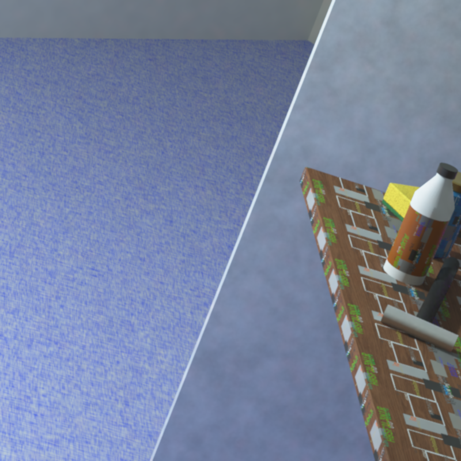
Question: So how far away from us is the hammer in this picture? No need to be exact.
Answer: ~11 feet.

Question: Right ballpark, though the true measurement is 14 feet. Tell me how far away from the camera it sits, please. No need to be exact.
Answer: 14 feet.

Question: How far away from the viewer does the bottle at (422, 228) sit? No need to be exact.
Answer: ~14 feet.

